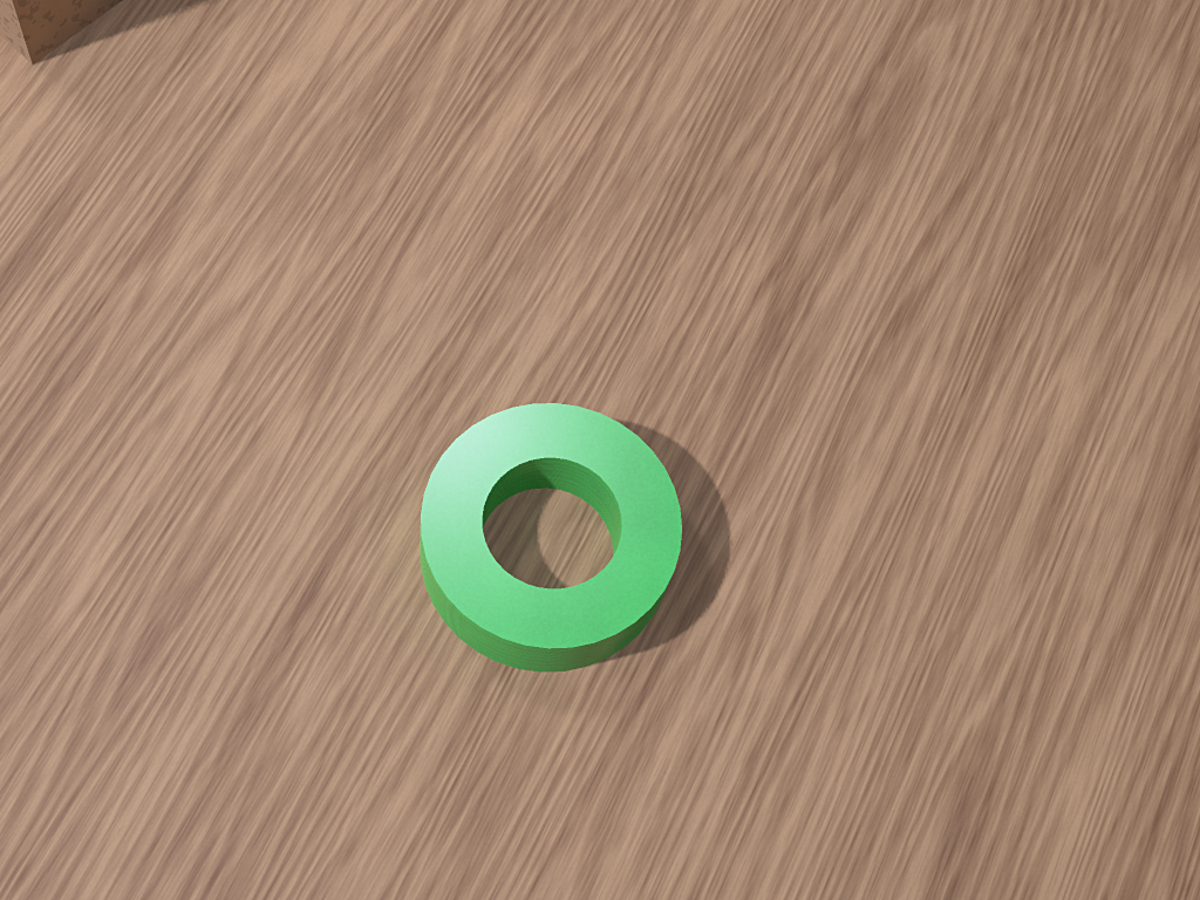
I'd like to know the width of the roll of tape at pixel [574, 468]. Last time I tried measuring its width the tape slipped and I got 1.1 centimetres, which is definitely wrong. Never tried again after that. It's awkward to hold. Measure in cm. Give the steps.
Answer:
Depth ~ 40.8 cm
Endpoints: (420, 537), (680, 537)
Apparent size = 680 - 420 = 260 px
Focal length ~ 1800 px
Actual size = depth * apparent size / focal length = 40.8 * 260 / 1800 = 5.9 cm
